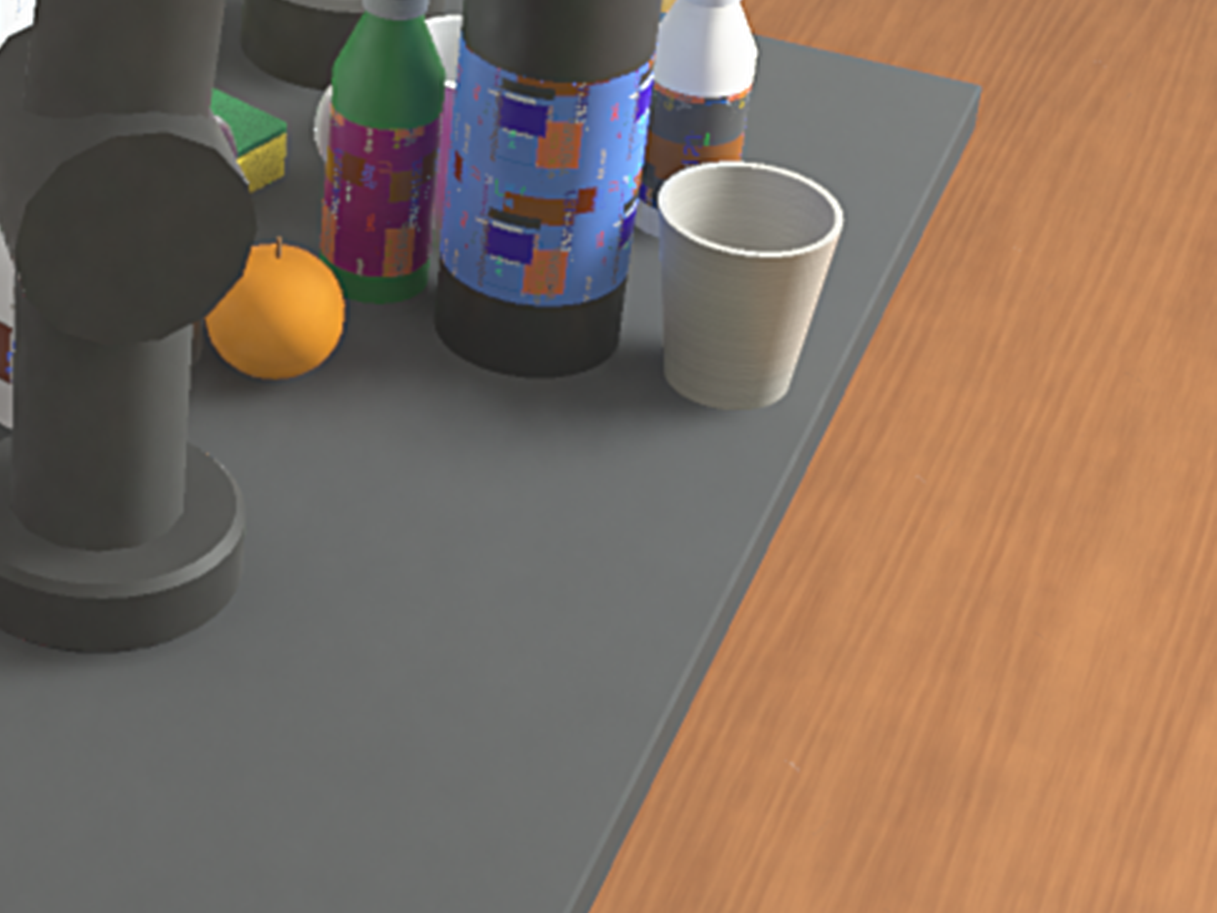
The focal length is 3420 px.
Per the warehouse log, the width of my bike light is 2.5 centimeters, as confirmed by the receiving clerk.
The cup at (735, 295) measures 7 centimeters across.
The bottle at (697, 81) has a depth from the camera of 164 centimeters.
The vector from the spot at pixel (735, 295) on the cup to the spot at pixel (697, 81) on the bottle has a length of 16 centimeters.
